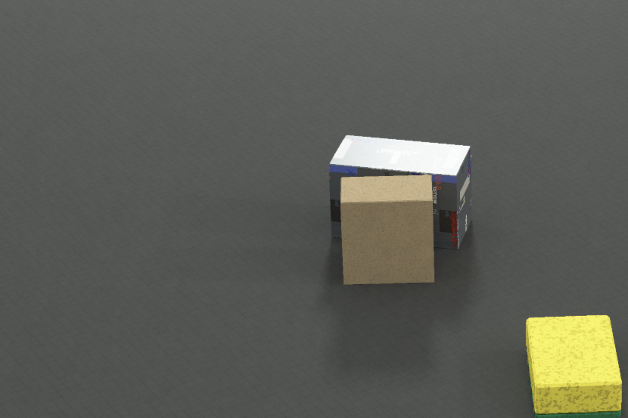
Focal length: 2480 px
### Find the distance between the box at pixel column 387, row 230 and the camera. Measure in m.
Around 2.15 m.

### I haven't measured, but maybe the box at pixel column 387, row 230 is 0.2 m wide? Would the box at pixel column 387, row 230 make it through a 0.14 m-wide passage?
Yep.

